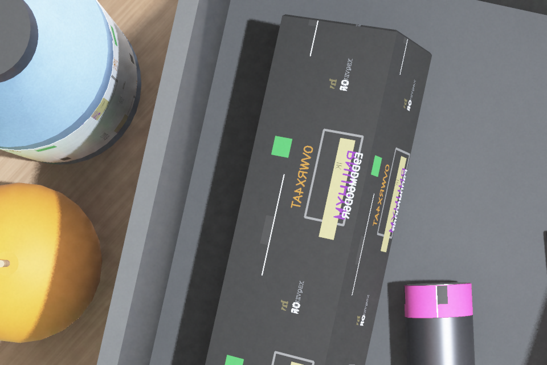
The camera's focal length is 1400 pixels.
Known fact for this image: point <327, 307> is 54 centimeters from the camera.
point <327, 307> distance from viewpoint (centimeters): 54
